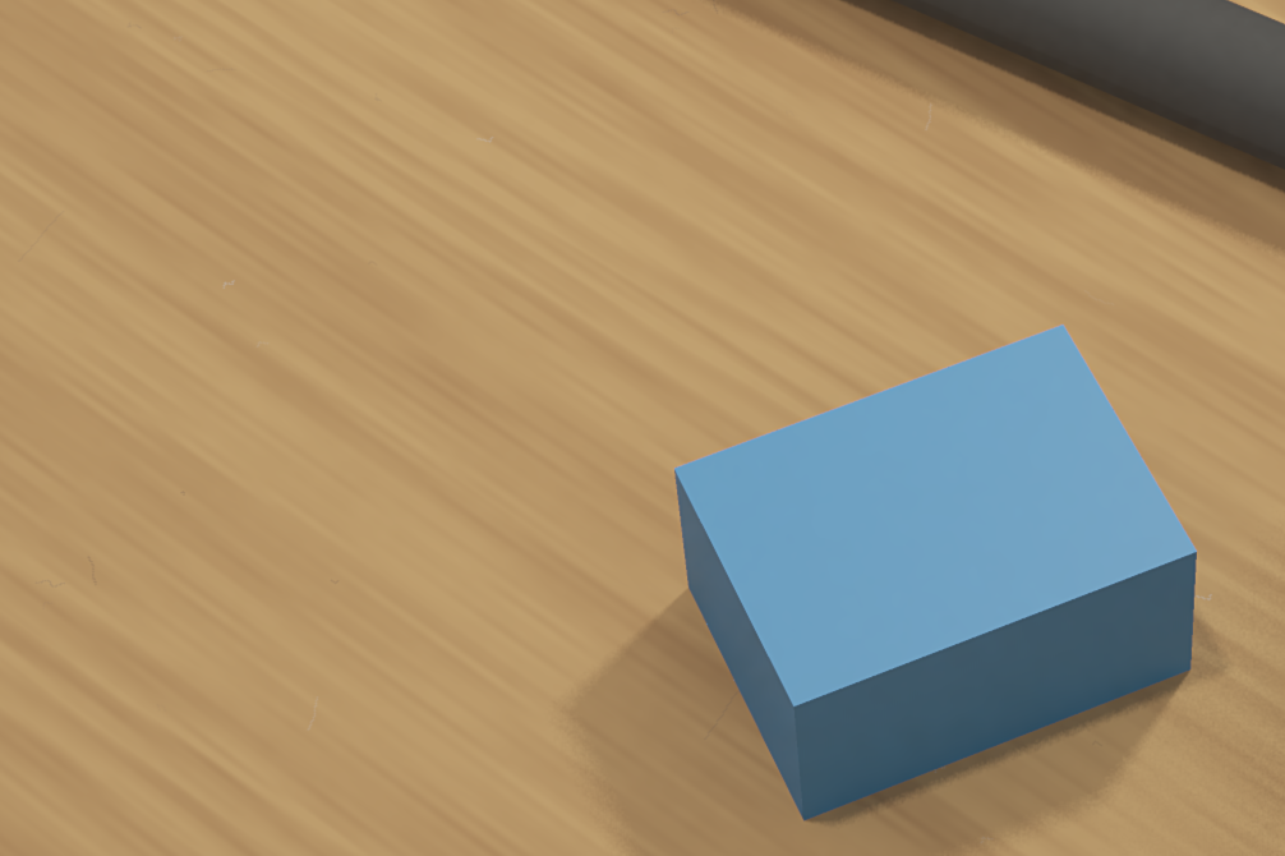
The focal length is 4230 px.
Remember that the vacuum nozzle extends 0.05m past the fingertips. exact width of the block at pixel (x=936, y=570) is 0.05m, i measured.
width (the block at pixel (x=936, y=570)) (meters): 0.05
